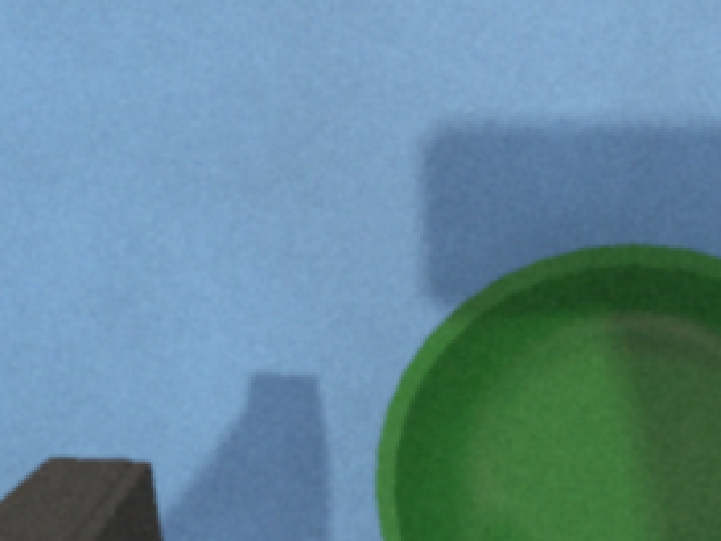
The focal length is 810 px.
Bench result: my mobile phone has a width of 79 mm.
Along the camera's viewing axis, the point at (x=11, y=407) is 168 mm out.
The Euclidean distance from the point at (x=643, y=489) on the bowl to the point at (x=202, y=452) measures 80 mm.
